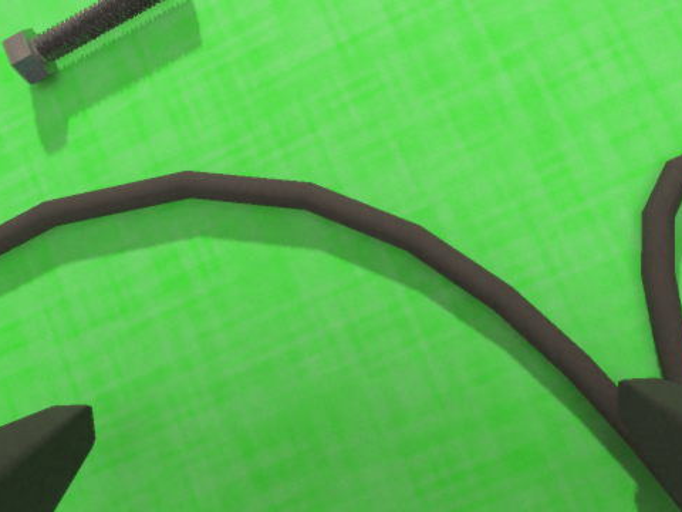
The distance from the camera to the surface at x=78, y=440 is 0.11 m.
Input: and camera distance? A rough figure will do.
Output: 0.11 m from the camera.
